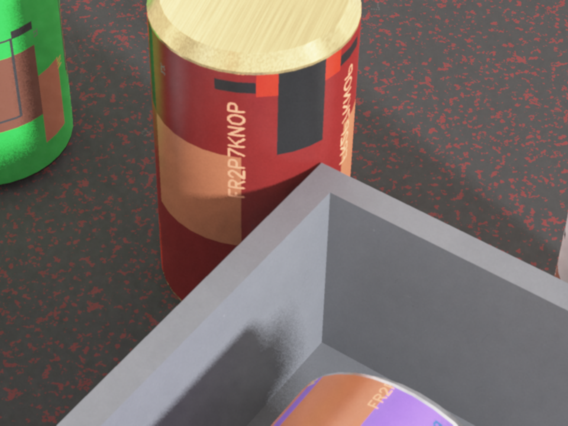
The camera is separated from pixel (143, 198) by 56.7 cm.
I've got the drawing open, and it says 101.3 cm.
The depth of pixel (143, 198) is 101.3 cm.
